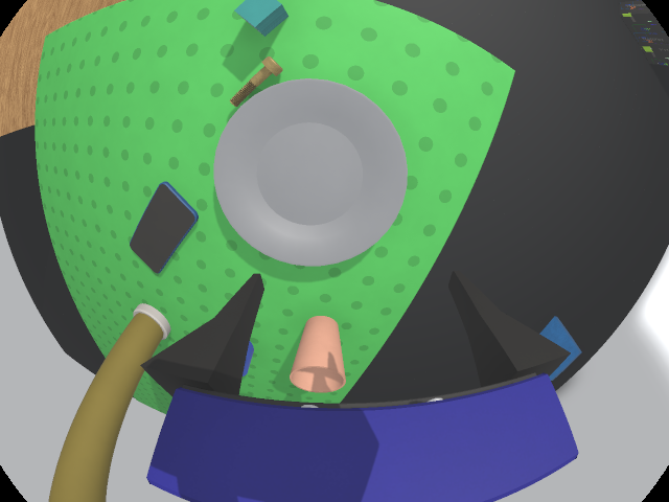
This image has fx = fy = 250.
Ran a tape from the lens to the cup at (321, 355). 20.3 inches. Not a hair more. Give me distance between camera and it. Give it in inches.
20.3 inches, as you mentioned.

